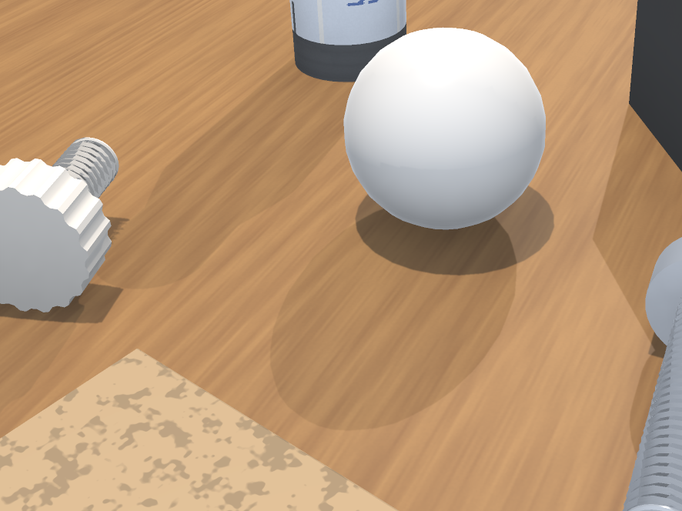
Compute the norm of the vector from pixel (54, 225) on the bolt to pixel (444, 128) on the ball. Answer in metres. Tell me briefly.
0.1 meters

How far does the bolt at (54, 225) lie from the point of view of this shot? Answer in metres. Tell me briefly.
0.259 meters or so.

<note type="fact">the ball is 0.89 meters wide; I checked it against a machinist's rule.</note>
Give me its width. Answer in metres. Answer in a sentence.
0.89 meters can't be right. It looks like about 0.054 meters.

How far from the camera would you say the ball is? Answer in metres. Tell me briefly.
Around 0.267 meters.

